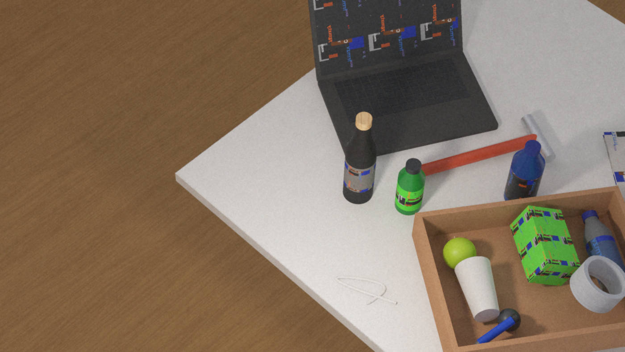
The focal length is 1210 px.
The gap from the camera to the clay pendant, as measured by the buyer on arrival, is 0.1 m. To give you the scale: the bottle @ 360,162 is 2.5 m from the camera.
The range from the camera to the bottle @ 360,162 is 2.5 m.
